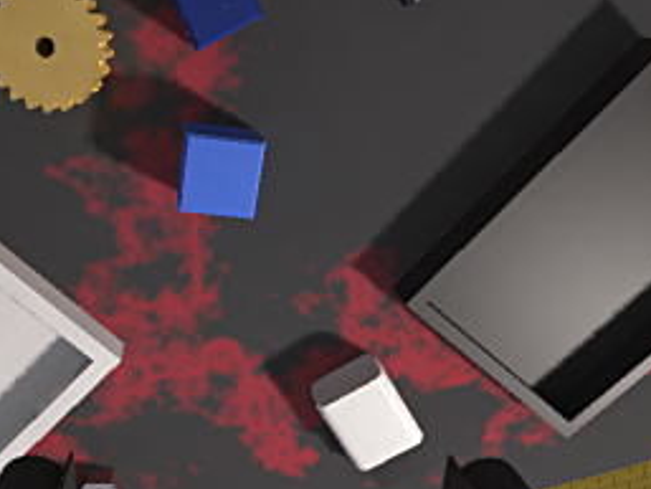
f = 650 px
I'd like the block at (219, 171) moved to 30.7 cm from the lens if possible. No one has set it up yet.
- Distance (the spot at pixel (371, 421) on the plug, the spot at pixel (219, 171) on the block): 11.8 cm
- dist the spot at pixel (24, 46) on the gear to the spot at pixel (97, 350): 10.9 cm
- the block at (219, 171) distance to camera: 21.1 cm
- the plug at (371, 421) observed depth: 26.1 cm
